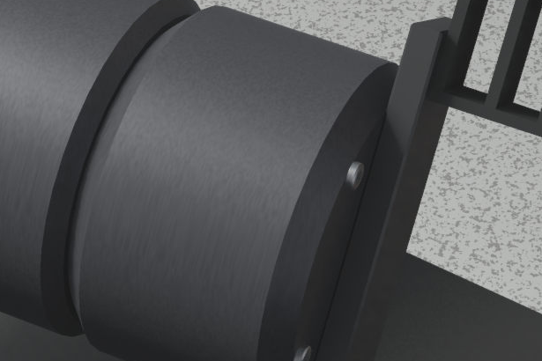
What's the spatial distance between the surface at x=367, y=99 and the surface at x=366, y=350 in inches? 2
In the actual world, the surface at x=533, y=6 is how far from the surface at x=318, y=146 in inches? 1.8
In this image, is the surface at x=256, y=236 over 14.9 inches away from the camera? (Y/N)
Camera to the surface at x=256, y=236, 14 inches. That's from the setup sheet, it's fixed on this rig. N
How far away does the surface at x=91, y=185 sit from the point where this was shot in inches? 14.4
